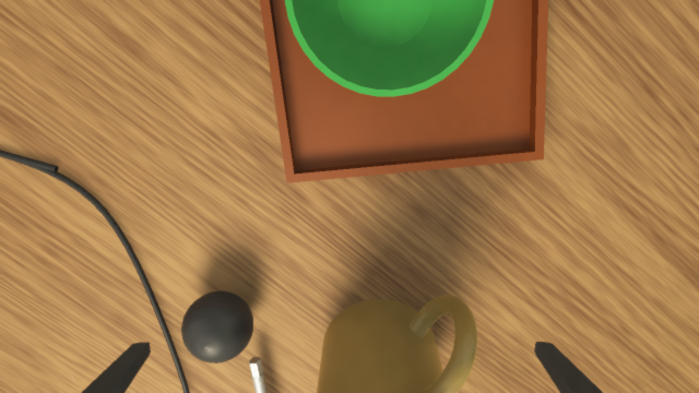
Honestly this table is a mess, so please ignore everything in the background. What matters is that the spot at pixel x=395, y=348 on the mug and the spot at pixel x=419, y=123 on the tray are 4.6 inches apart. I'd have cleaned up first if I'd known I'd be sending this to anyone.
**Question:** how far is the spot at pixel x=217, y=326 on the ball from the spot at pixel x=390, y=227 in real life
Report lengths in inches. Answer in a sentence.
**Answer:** Measured in 3D, the distance from the spot at pixel x=217, y=326 on the ball to the spot at pixel x=390, y=227 is 4.3 inches.

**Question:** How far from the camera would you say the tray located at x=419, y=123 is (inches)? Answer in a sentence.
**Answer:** The distance from the camera to the tray located at x=419, y=123 is 9.1 inches.

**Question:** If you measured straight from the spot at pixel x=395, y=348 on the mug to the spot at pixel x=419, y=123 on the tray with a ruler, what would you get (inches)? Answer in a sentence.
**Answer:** Going straight from the spot at pixel x=395, y=348 on the mug to the spot at pixel x=419, y=123 on the tray covers 4.6 inches.

